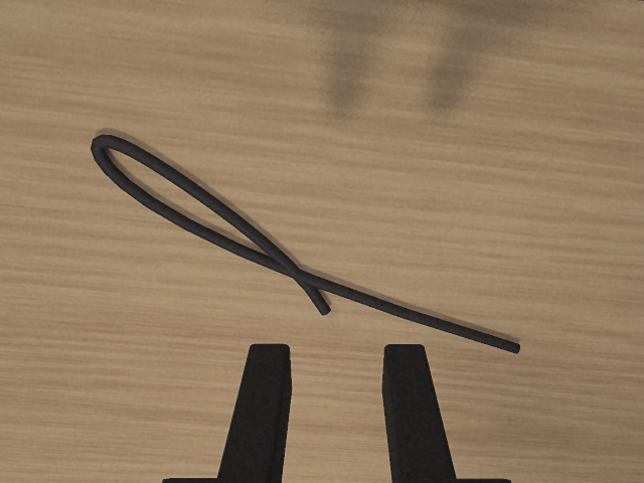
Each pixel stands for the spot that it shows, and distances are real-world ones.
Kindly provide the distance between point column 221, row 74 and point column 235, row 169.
45 millimetres
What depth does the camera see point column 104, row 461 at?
332 millimetres
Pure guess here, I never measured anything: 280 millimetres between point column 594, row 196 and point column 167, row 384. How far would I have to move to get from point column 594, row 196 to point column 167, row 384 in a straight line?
269 millimetres
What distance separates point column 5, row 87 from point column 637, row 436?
425 millimetres
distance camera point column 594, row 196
241 millimetres
